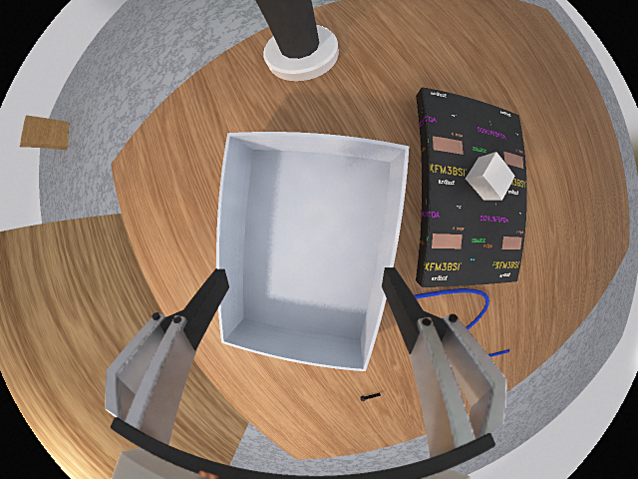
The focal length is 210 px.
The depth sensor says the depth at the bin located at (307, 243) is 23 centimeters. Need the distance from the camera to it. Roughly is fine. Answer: No need to estimate: it's 23 centimeters.
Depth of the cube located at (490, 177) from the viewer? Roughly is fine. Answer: The depth is 15 centimeters.
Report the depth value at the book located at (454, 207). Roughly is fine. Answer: It's 19 centimeters away.
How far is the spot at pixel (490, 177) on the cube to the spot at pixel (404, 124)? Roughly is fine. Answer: 11 centimeters
